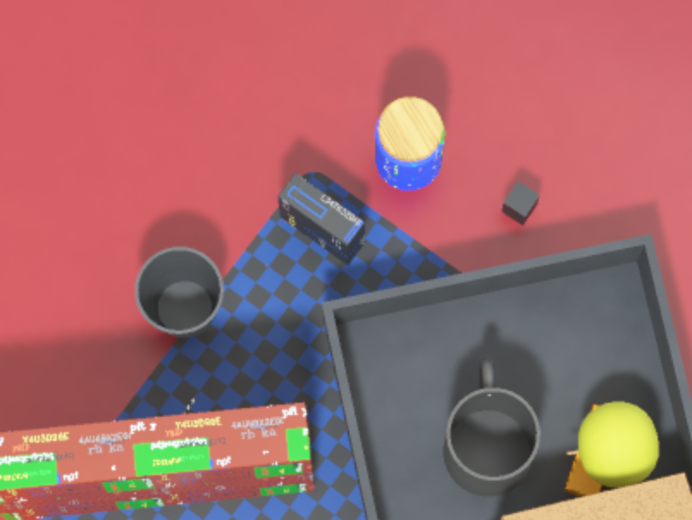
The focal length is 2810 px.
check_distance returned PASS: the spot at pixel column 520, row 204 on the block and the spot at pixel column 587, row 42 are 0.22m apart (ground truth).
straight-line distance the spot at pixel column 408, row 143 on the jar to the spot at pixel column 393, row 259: 0.17m.
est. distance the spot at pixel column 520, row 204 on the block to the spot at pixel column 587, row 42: 0.22m.
